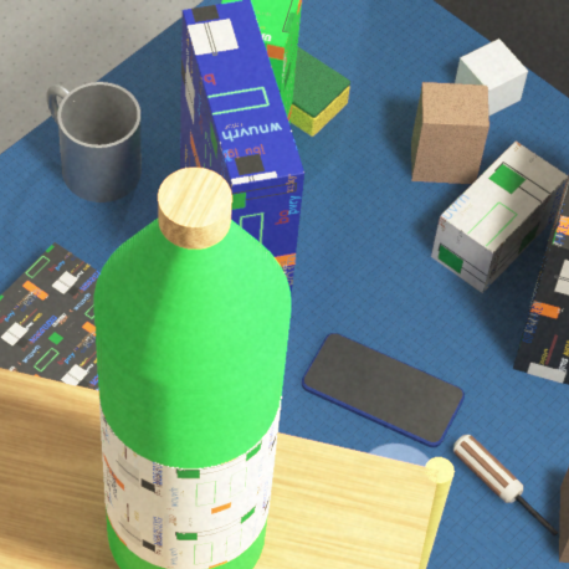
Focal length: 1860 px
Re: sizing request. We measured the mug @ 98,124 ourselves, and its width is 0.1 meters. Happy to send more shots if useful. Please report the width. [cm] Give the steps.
Real size = 10.0 cm (your figure)
No estimate is needed, so the answer is 10.0 cm.
